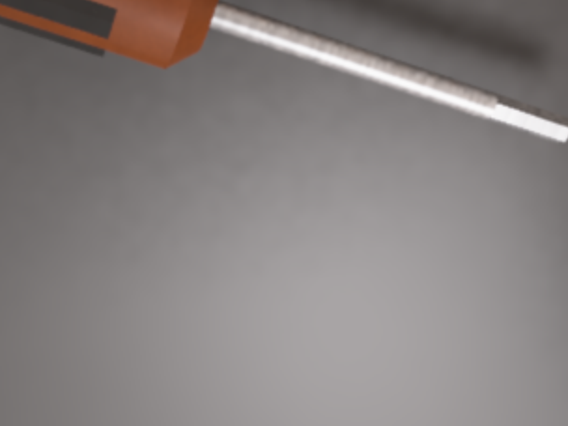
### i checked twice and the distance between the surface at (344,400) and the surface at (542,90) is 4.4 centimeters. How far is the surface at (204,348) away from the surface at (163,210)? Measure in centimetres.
1.9

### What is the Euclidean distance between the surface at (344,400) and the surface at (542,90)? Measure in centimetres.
4.4

